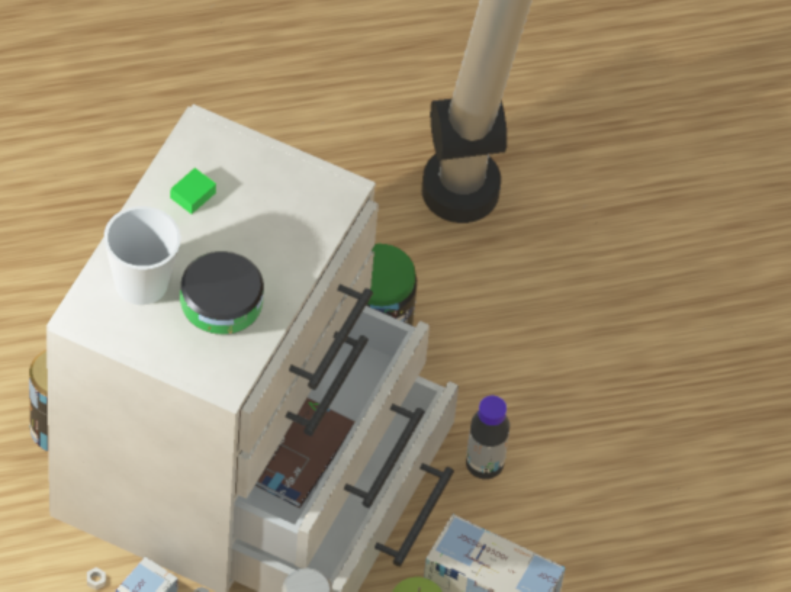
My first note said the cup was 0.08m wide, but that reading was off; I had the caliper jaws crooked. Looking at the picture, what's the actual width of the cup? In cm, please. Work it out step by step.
Distance from the camera ~ 445.4 cm
Edge pixels: (108, 255), (174, 255)
Apparent size = 174 - 108 = 66 px
Focal length ~ 4370 px
Physical size = distance from the camera * apparent size / focal length = 445.4 * 66 / 4370 = 6.7 cm
